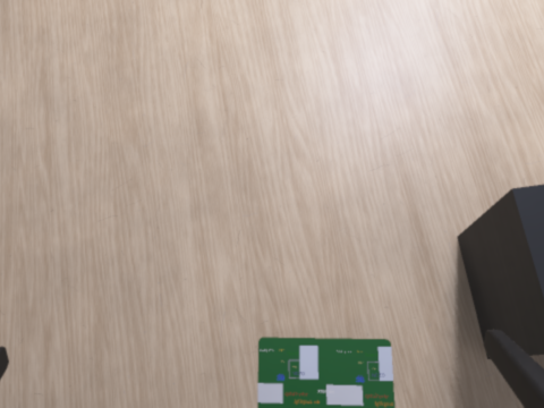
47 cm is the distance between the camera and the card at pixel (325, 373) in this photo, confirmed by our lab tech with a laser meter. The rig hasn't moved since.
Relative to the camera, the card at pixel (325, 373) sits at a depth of 47 cm.
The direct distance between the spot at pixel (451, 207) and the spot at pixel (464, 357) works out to 13.7 cm.
